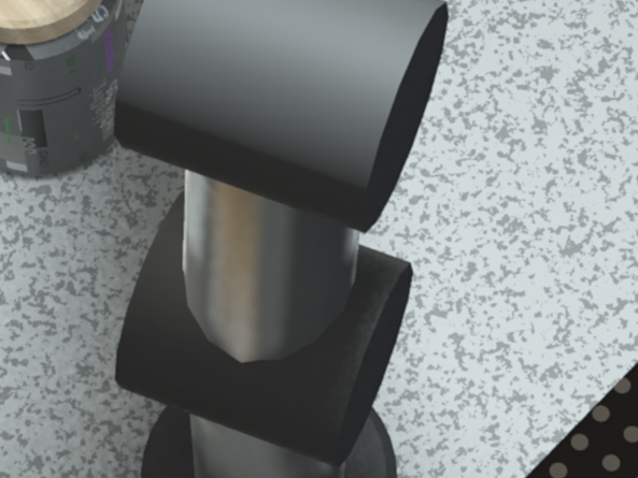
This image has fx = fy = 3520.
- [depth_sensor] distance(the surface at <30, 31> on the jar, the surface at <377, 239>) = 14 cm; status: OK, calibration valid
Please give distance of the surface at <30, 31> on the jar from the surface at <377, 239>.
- 14 cm
